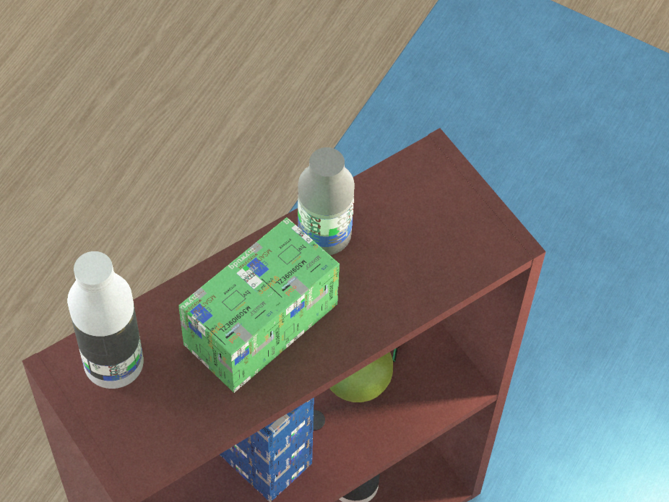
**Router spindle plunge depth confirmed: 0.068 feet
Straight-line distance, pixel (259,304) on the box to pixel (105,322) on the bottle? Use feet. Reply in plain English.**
roughly 0.4 feet

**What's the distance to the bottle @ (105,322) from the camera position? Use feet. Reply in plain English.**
About 4.1 feet.

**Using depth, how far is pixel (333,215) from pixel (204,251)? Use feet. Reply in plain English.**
I get 5 feet.

